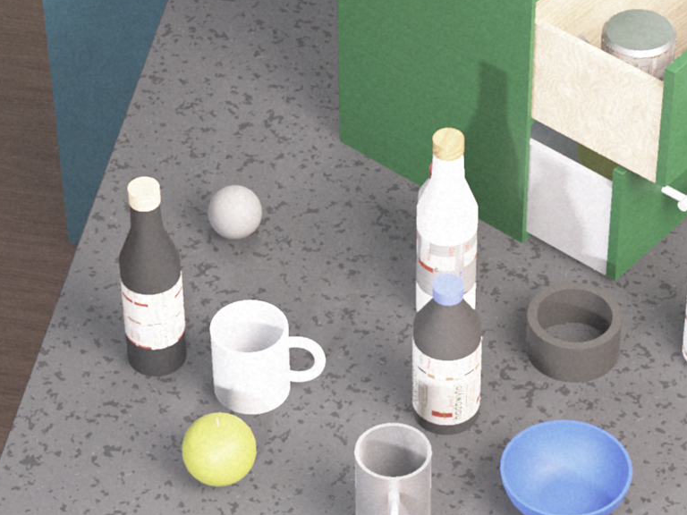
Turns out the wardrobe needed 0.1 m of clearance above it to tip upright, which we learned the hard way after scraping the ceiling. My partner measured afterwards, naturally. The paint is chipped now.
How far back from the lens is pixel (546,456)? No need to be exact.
That's 2.8 m.
